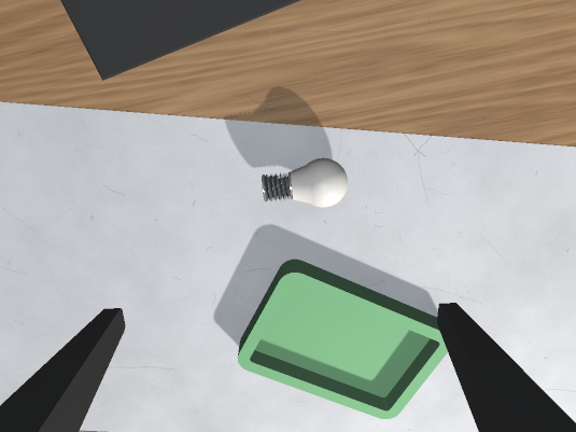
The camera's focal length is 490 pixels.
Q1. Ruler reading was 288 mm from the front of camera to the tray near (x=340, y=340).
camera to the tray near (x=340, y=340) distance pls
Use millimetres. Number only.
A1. 288

